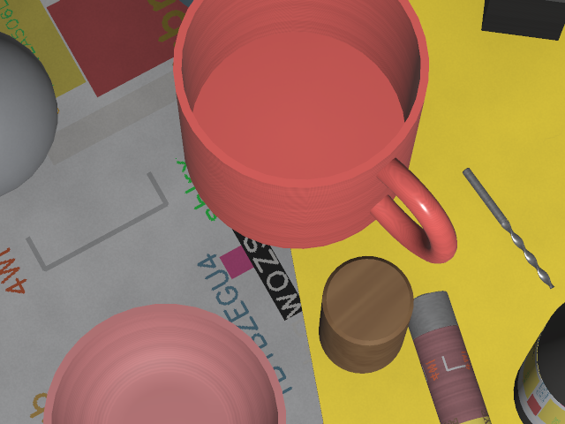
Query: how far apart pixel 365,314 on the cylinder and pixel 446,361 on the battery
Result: It comes to 2 inches.
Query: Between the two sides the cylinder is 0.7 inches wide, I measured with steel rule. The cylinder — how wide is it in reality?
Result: 0.7 inches wide.
